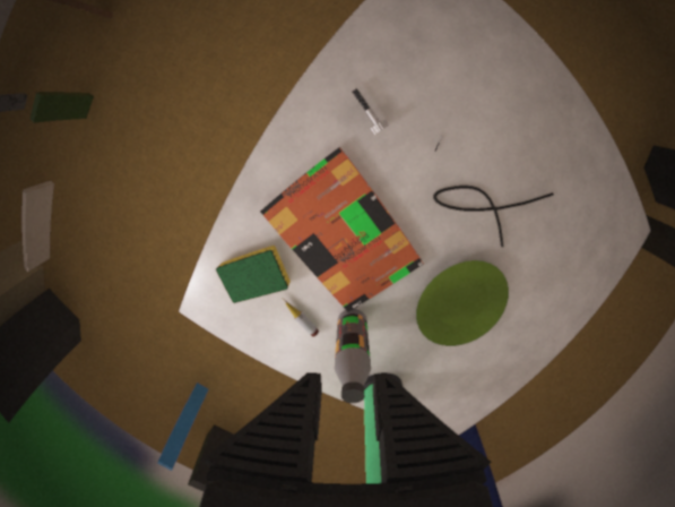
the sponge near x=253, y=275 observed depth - 410 mm
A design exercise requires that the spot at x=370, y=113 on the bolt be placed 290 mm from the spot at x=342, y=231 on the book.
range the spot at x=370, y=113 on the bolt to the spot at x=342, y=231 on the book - 167 mm
